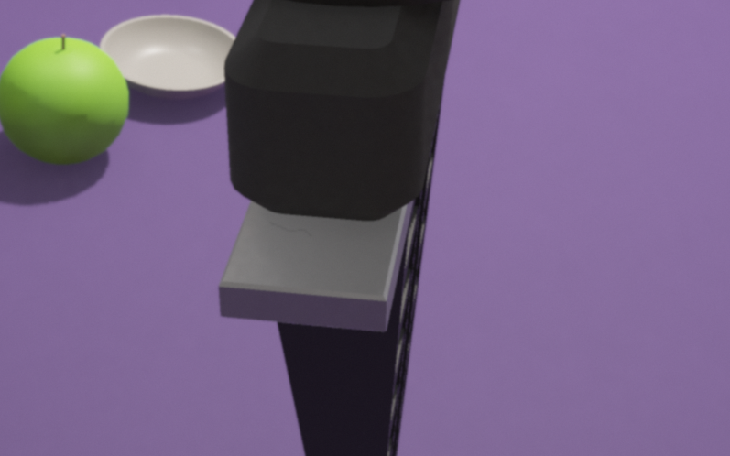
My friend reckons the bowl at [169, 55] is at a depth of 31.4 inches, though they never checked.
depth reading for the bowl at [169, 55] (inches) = 41.3
